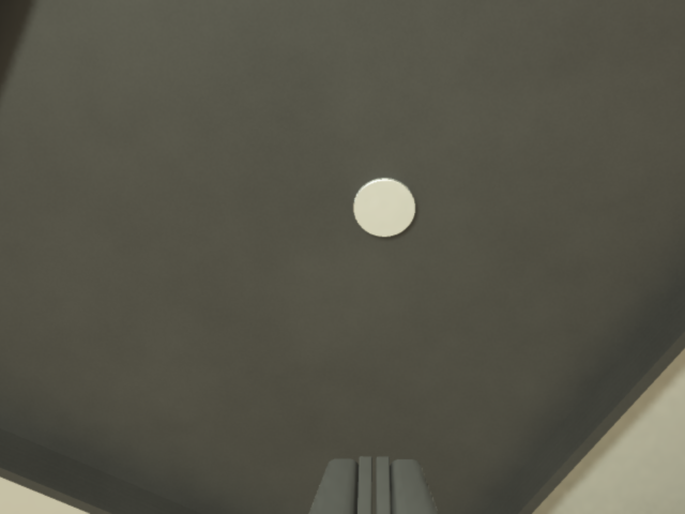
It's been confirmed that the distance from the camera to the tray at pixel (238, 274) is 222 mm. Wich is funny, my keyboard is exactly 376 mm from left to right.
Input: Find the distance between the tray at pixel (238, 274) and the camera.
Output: 222 mm
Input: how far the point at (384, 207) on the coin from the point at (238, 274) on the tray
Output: 48 mm
